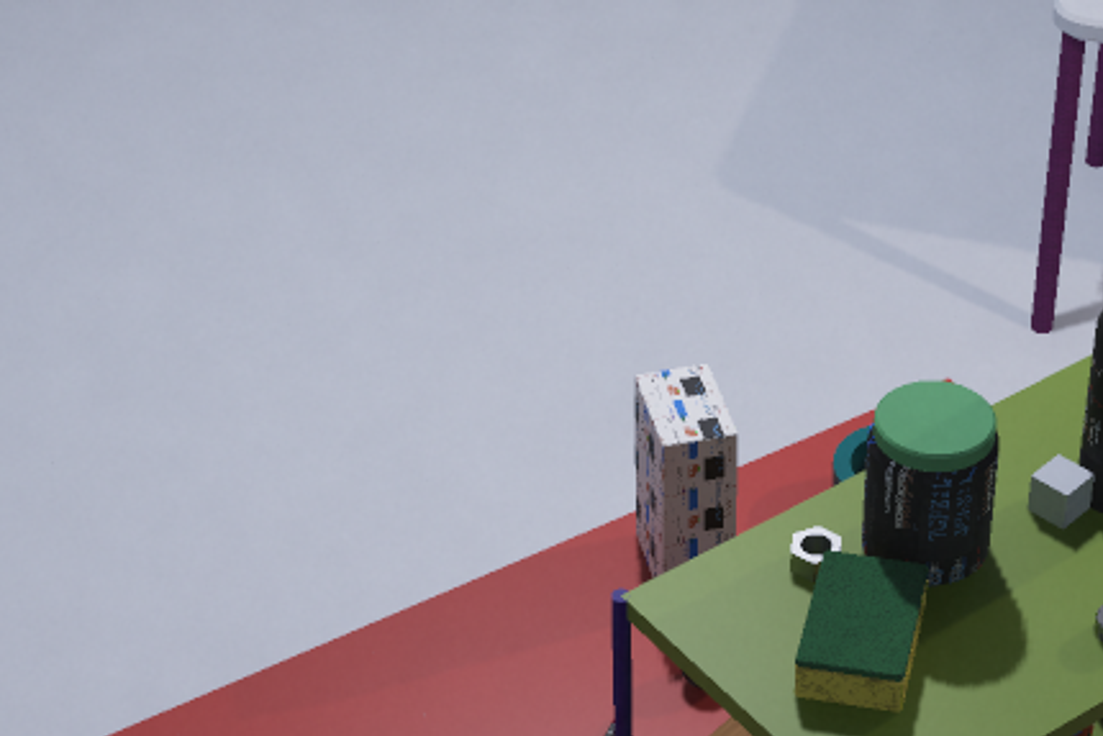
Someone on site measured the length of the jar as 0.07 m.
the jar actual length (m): 0.07
